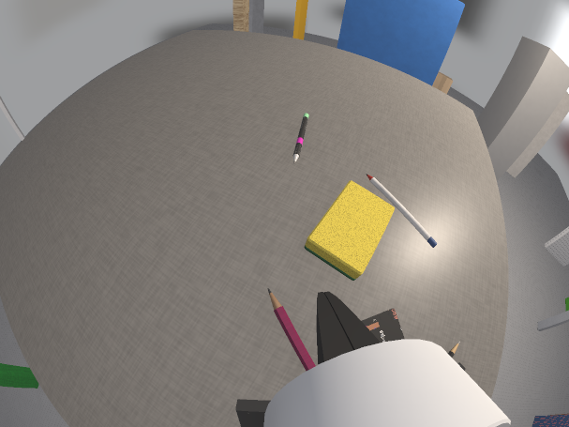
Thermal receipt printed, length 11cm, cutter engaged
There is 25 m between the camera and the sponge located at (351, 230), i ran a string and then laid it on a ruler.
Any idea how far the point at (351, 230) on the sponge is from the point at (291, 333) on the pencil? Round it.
about 13cm
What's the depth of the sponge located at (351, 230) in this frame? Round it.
25 m can't be right. It looks like about 25cm.
